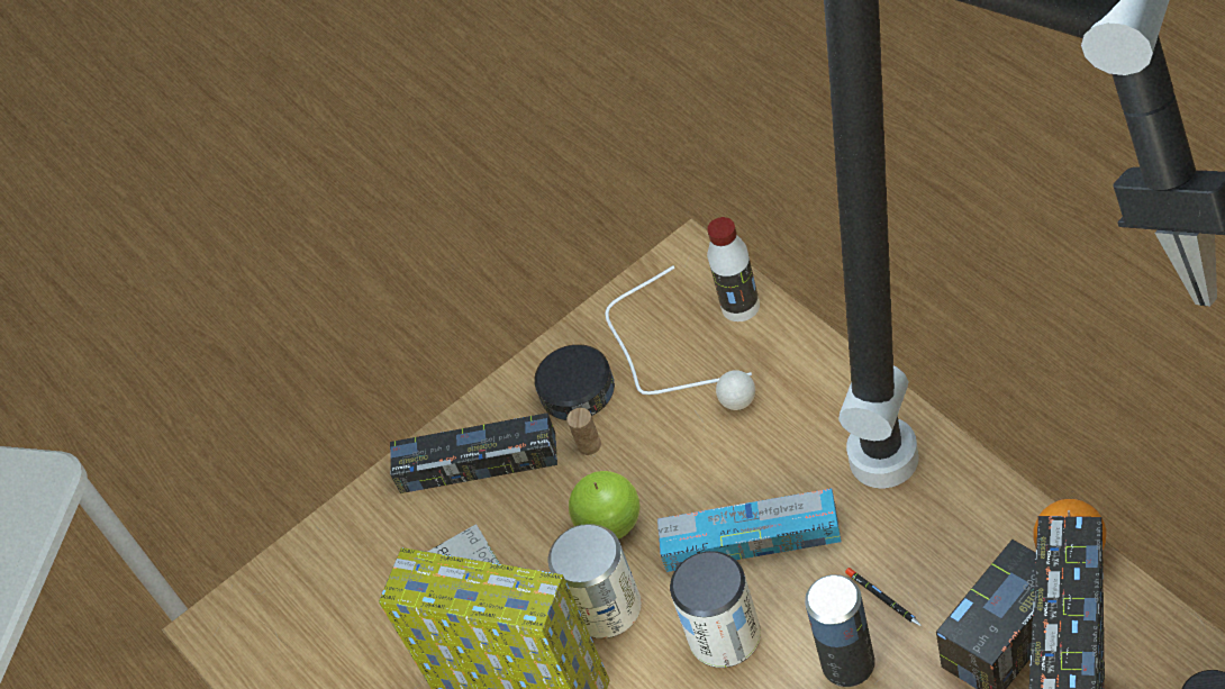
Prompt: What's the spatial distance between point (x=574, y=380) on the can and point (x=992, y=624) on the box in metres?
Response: approximately 0.57 metres

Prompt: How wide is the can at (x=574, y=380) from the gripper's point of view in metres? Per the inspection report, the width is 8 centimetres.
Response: 0.08 metres

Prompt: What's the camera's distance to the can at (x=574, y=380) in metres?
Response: approximately 2.1 metres

